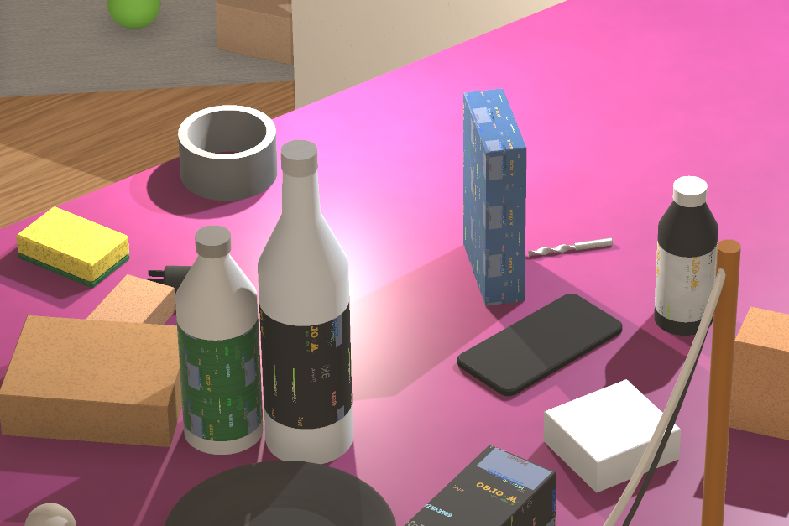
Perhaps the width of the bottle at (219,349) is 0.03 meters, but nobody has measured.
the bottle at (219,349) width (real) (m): 0.07
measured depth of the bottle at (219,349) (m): 2.76
